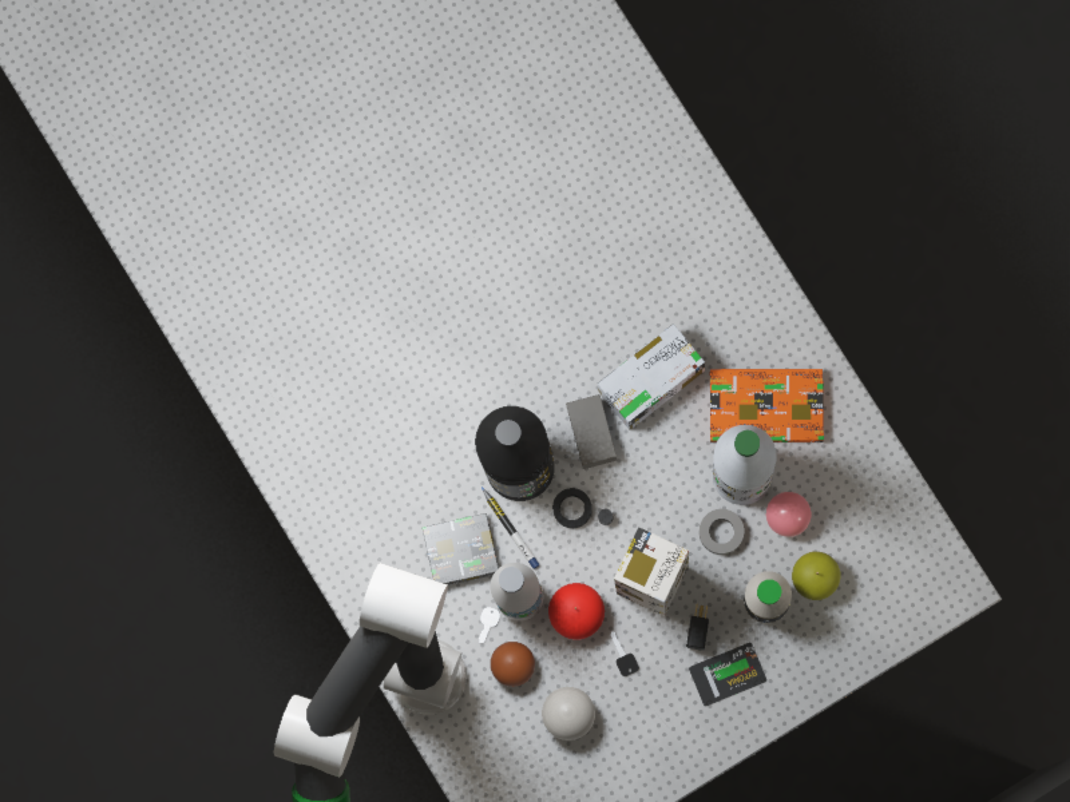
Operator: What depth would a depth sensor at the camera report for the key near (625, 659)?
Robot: approx. 4.24 m
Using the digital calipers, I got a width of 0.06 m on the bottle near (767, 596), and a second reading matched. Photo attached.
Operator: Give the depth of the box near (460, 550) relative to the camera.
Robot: approx. 4.56 m
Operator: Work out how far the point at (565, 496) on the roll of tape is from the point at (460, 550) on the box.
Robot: approx. 0.16 m
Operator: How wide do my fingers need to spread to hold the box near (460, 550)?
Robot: approx. 0.09 m
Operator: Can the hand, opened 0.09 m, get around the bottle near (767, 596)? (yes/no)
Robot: yes
